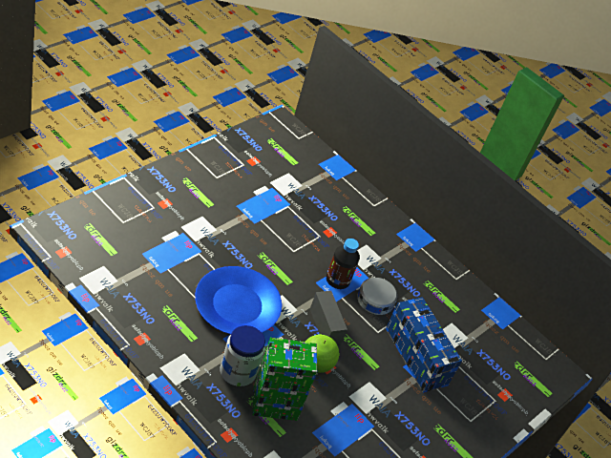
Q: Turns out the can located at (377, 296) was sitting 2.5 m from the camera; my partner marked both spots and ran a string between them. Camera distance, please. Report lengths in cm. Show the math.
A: Distance from the camera = 250.0 cm, as given
No estimate is needed, so the answer is 250.0 cm.
